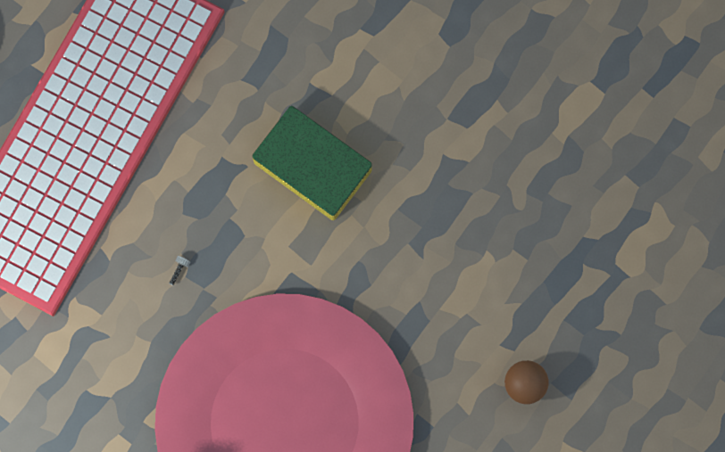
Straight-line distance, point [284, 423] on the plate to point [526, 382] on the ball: 24 centimeters.
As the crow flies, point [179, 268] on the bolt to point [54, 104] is 21 centimeters.
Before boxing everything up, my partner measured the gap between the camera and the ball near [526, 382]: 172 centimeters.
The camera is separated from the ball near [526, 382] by 172 centimeters.
